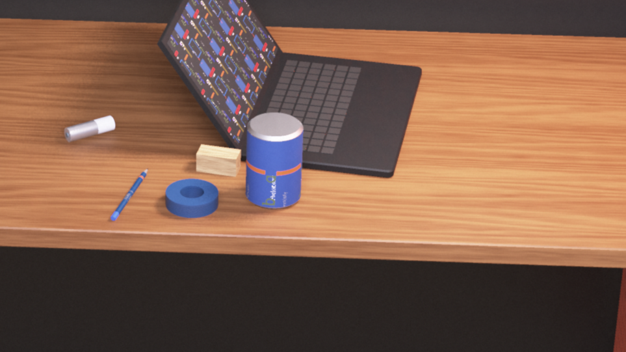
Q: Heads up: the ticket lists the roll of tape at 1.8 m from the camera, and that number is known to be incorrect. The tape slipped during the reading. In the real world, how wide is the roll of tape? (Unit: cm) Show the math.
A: Distance from the camera ≈ 291.1 cm
Edge pixels: (166, 198), (218, 198)
Apparent size = 218 − 166 = 52 px
Focal length ≈ 2210 px
Actual size = distance from the camera × apparent size ÷ focal length = 291.1 × 52 ÷ 2210 = 6.8 cm
